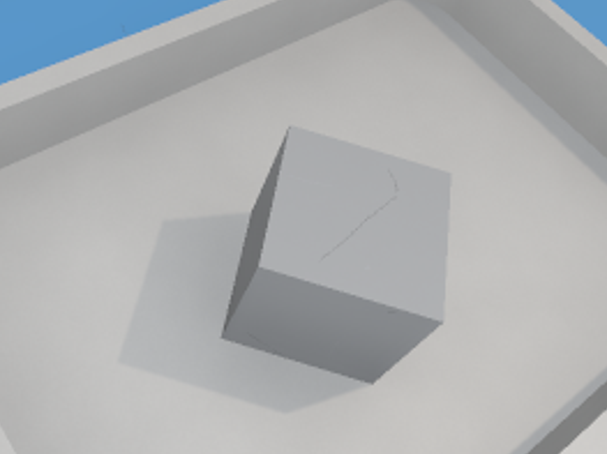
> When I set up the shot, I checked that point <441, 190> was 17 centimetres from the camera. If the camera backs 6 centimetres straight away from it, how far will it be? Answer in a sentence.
Going by the figure you gave, it's 23 centimetres.
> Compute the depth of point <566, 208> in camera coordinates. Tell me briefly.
Depth: 23.3 centimetres.
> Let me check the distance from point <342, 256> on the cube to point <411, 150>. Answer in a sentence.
I get 8.4 centimetres.
